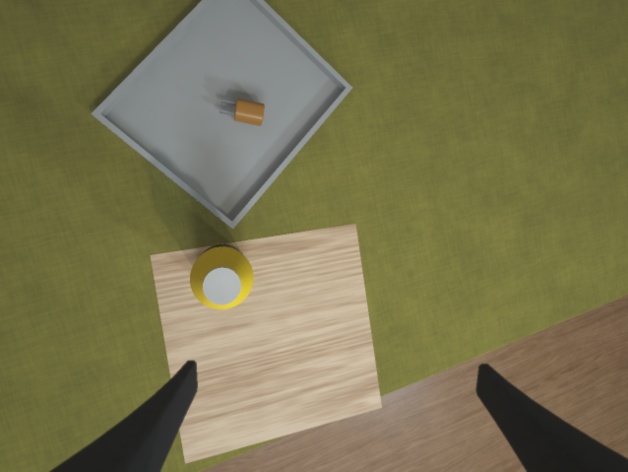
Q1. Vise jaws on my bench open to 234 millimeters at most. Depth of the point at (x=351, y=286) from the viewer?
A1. ~503 millimeters

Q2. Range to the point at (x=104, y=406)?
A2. ~433 millimeters

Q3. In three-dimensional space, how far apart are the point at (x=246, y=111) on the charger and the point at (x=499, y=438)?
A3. ~1615 millimeters

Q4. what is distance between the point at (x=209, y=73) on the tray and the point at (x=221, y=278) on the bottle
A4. ~286 millimeters

